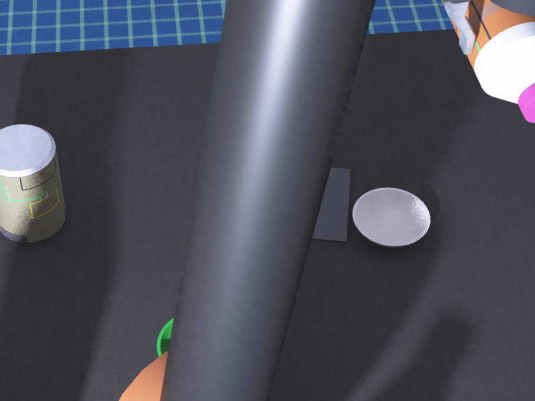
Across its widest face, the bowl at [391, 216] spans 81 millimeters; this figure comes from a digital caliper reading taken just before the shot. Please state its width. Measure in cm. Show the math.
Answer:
Real size = 8.1 cm (your figure)
So the width is 8.1 cm.
